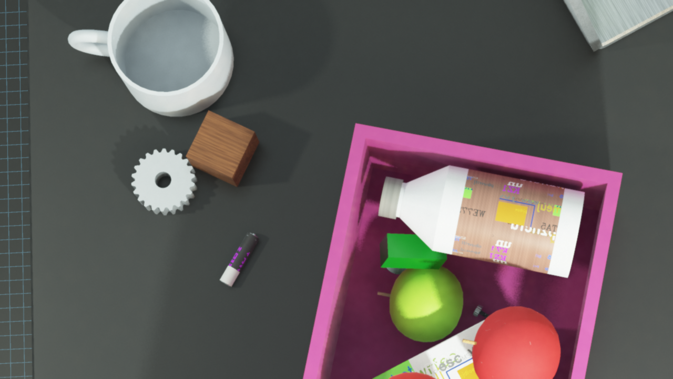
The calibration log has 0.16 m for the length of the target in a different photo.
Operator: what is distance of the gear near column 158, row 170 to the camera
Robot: Somewhere near 1.84 m.
